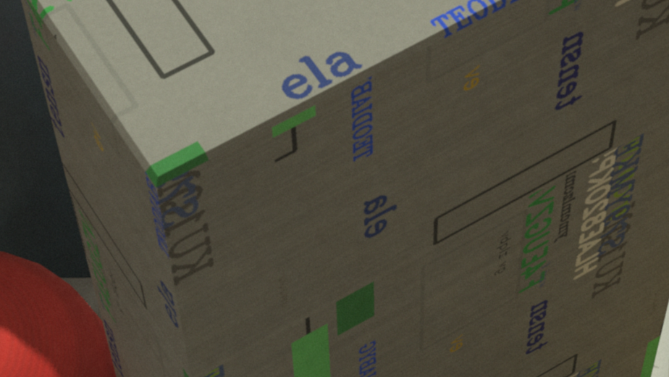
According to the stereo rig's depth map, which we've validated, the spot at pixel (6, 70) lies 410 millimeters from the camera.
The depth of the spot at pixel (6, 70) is 410 millimeters.
